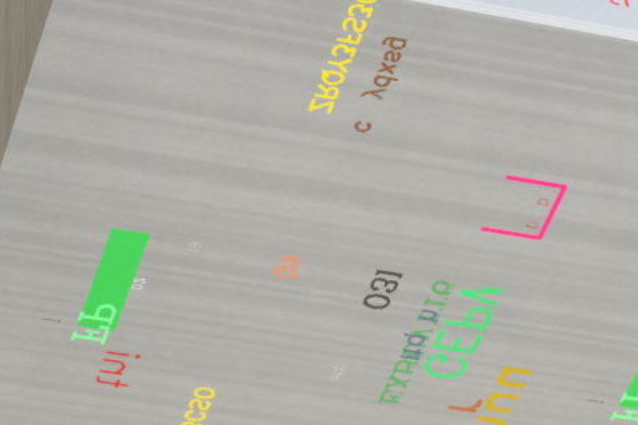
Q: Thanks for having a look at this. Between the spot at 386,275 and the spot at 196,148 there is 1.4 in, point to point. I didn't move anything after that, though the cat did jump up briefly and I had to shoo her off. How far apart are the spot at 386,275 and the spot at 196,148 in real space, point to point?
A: 1.4 in.
